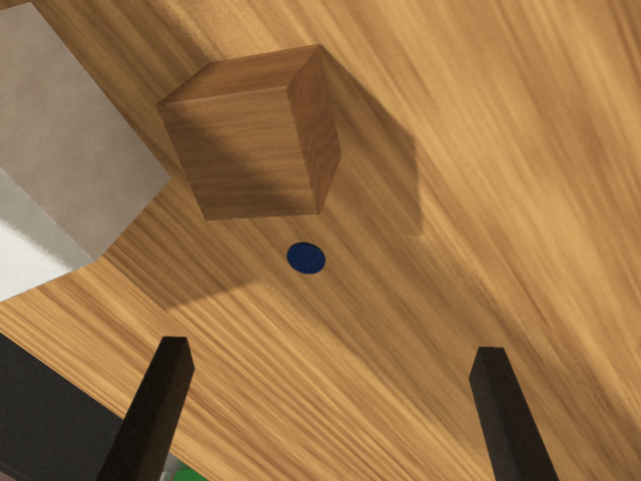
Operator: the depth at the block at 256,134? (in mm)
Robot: approx. 159 millimeters
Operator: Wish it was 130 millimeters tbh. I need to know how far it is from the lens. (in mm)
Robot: approx. 159 millimeters
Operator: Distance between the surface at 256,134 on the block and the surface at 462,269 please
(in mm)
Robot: approx. 137 millimeters
